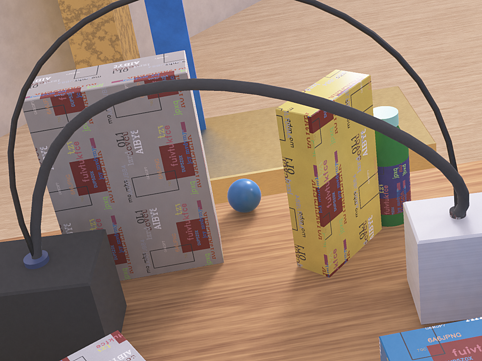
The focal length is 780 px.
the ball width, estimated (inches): 1.5
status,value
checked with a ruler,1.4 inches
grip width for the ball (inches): 1.4
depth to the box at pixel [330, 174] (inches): 26.8
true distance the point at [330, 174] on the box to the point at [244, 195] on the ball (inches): 6.2
